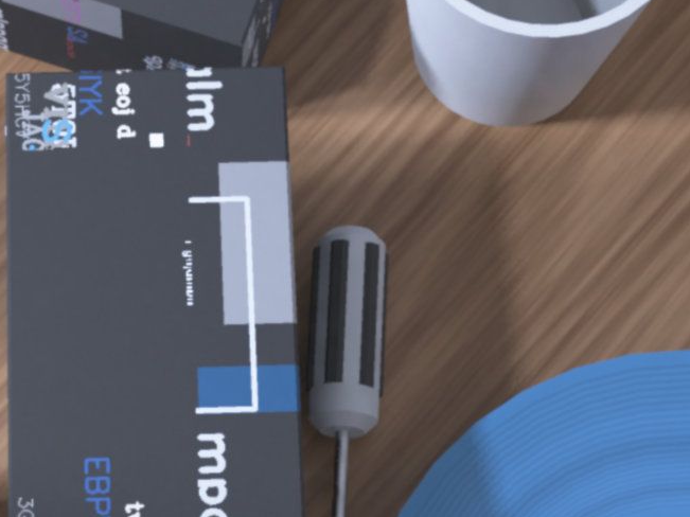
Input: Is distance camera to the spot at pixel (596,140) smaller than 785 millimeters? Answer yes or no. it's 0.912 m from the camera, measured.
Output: No.
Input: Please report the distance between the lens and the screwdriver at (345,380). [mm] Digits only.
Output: 851
